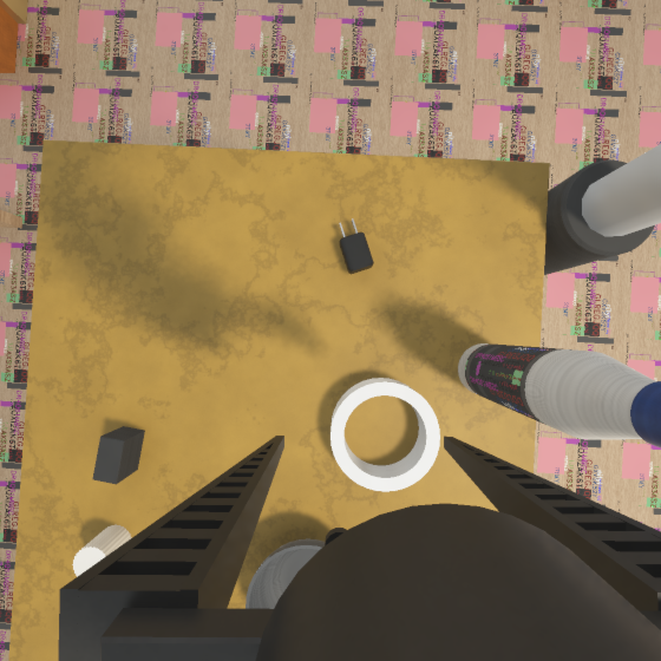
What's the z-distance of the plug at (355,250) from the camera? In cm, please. Depth: 26.5 cm.
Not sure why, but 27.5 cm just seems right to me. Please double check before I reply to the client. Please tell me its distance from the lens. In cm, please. Somewhere near 26.5 cm.
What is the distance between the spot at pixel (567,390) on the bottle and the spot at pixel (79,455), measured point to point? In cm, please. 42.1 cm
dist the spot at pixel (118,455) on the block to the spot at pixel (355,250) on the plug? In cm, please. They're about 29 cm apart.
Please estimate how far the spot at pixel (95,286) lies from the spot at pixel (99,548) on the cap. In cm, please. It comes to 25 cm.
